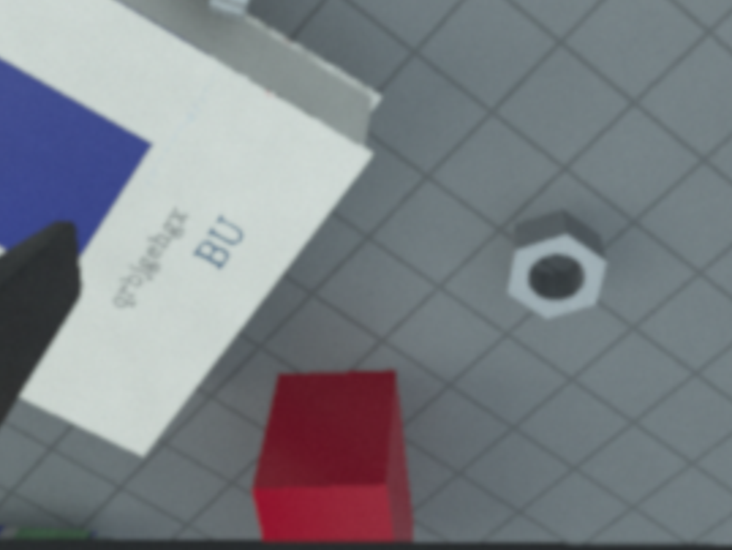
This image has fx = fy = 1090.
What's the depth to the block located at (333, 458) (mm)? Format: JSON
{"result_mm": 322}
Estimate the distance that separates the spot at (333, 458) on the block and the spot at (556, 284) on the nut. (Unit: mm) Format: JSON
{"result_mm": 82}
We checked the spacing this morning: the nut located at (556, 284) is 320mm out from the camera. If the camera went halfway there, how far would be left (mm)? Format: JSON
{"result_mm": 160}
